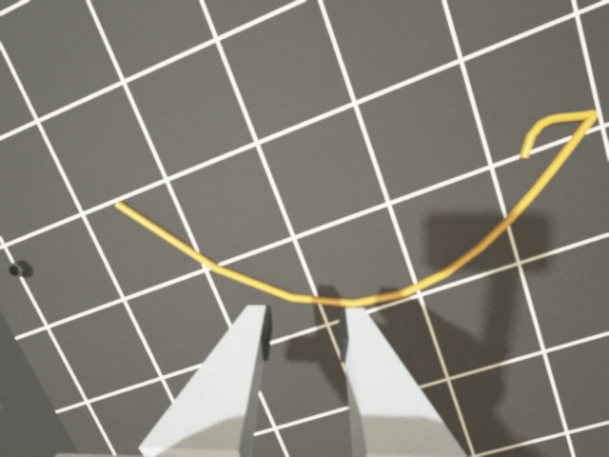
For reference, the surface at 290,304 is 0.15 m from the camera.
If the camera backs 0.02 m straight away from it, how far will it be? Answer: That would be 0.17 m.
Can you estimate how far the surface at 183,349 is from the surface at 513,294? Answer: It comes to 0.161 m.
